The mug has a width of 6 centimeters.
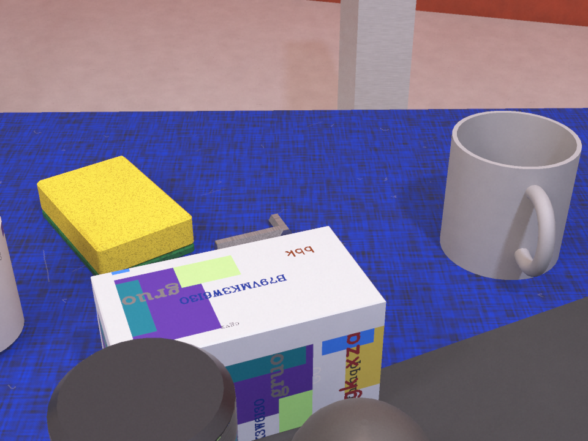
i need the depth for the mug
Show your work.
Physical size = 6.0 cm (from the question)
Endpoints: (446, 188), (569, 202)
Apparent size = √((569 - 446)² + (202 - 188)²) = 124 px
Focal length ≈ 830 px
Distance = focal length · physical size / apparent size = 830 · 6.0 / 124 = 40.2 cm
